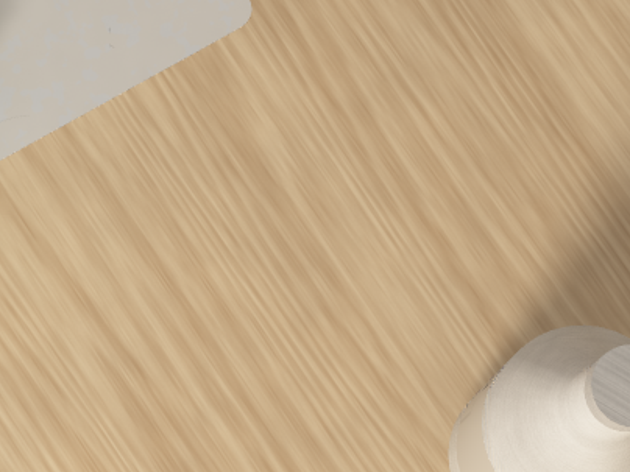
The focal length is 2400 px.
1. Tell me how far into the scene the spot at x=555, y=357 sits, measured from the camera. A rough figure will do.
96 centimetres
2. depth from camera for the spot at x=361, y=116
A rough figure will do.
120 centimetres
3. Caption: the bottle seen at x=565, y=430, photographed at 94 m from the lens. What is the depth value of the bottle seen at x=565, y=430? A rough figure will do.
Roughly 94 centimetres. The 94 m figure must have the wrong number or unit.
